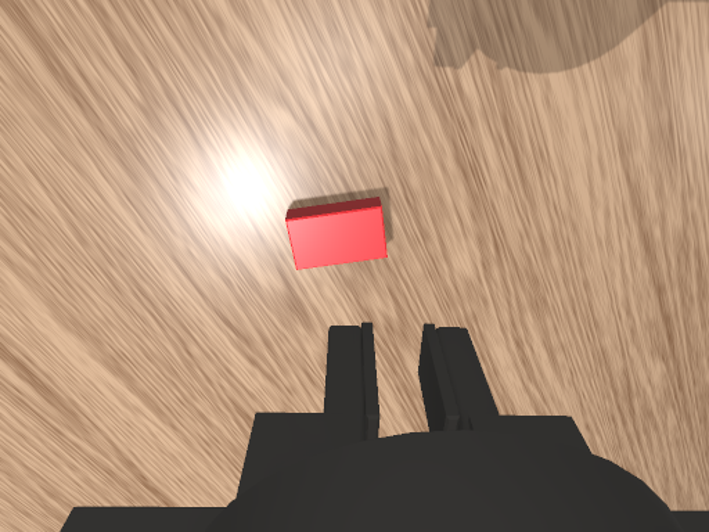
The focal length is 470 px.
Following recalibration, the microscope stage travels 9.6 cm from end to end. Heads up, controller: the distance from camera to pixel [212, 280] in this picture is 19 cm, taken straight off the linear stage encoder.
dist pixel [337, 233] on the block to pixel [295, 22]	7 cm
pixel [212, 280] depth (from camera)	19 cm
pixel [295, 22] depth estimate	14.7 cm
